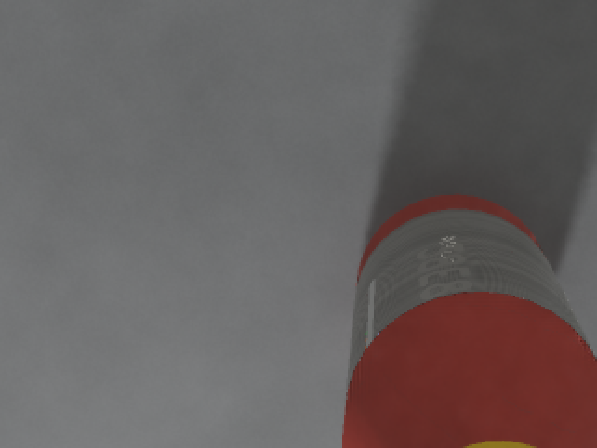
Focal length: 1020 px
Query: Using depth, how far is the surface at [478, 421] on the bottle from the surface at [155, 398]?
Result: Between the surface at [478, 421] on the bottle and the surface at [155, 398], the distance is 14 cm.
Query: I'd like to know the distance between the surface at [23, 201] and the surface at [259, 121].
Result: The 3D distance between the surface at [23, 201] and the surface at [259, 121] comes to 7 cm.
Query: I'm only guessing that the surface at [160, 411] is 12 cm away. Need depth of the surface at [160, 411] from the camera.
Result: Measured from the camera, the surface at [160, 411] is 29 cm away.
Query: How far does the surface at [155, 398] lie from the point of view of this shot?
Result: The surface at [155, 398] is at a depth of 29 cm.
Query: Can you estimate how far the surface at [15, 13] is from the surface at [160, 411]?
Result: The 3D distance between the surface at [160, 411] and the surface at [15, 13] comes to 11 cm.
